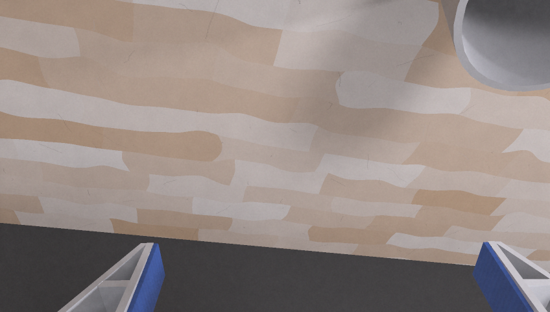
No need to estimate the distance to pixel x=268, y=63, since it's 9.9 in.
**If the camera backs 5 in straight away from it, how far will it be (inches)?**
14.9 in

